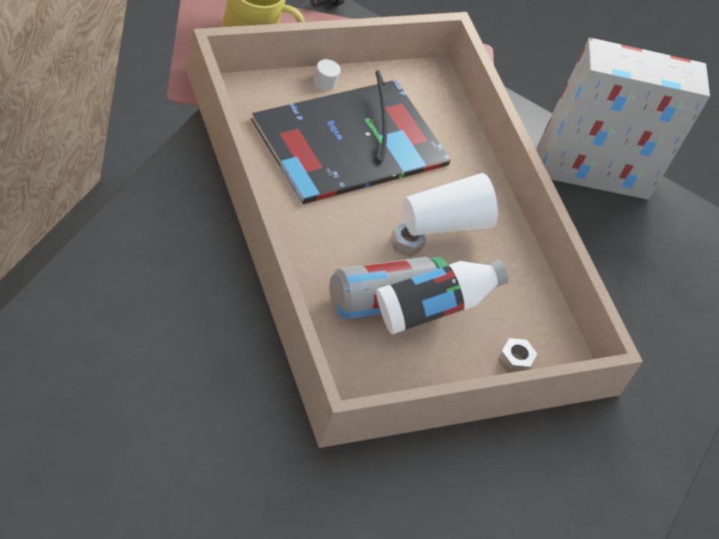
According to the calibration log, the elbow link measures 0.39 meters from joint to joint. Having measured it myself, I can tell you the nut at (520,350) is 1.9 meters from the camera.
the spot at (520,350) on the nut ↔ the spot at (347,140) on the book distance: 0.38 meters
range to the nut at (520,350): 1.9 meters
